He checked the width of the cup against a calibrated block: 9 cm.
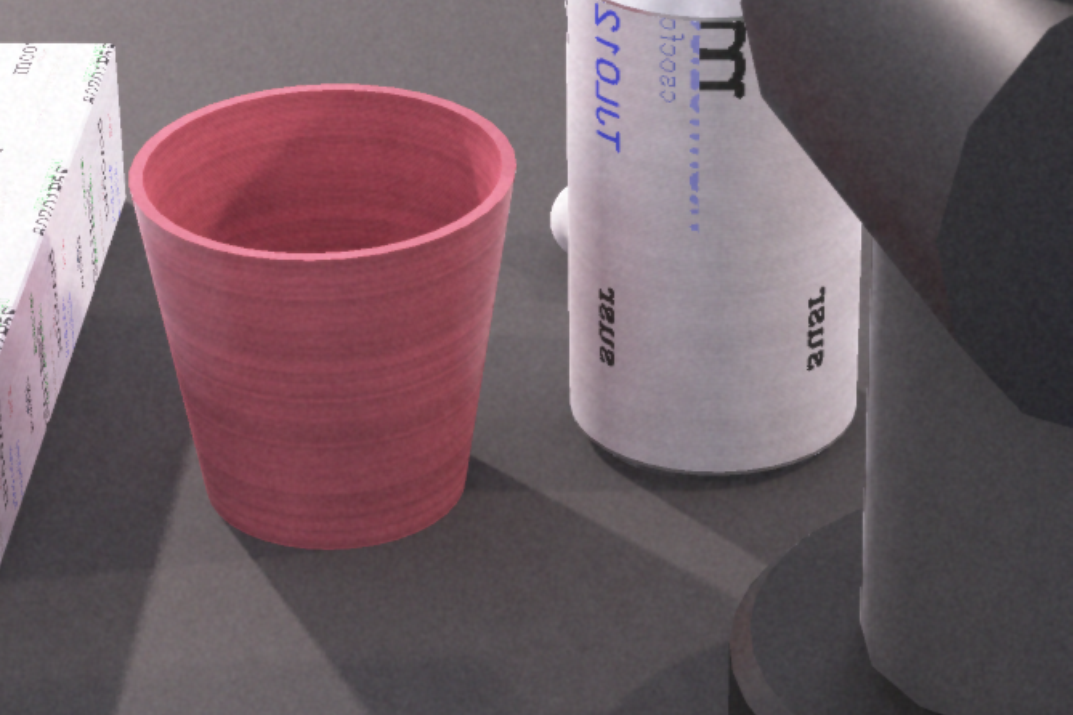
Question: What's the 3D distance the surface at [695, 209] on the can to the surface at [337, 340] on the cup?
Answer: around 10 cm

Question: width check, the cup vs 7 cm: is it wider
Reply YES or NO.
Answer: YES

